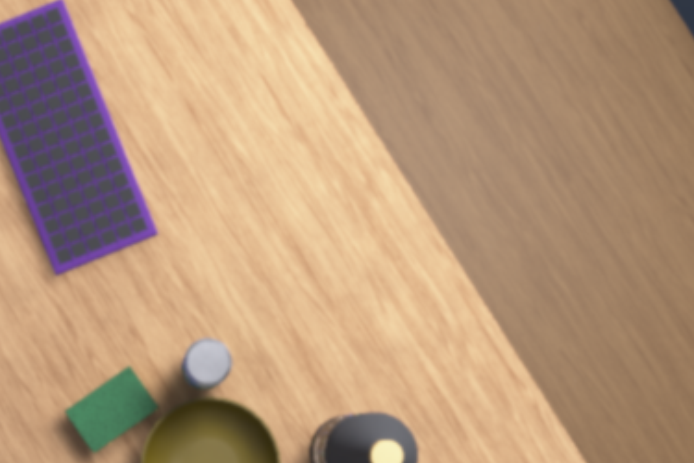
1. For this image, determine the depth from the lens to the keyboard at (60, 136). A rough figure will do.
Approximately 6 ft
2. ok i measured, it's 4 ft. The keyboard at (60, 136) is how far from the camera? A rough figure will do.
4 ft
